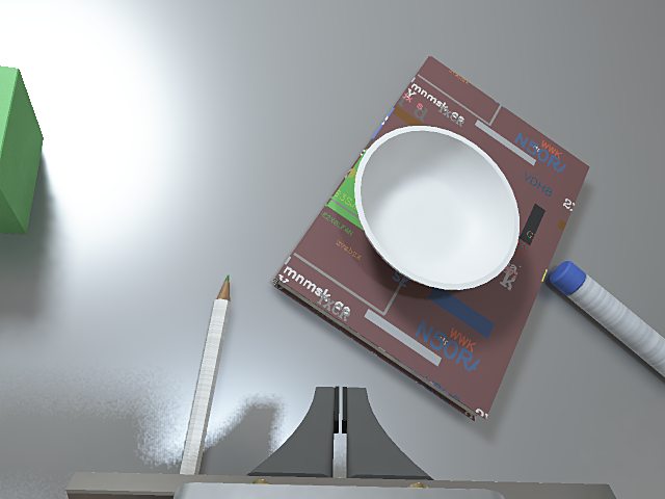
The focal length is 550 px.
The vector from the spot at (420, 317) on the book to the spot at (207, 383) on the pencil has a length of 0.108 m.
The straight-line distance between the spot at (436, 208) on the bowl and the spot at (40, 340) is 0.201 m.
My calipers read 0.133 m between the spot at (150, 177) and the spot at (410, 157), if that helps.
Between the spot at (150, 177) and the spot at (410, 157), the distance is 0.133 m.
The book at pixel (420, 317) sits 0.272 m from the camera.
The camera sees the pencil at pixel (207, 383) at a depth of 0.237 m.
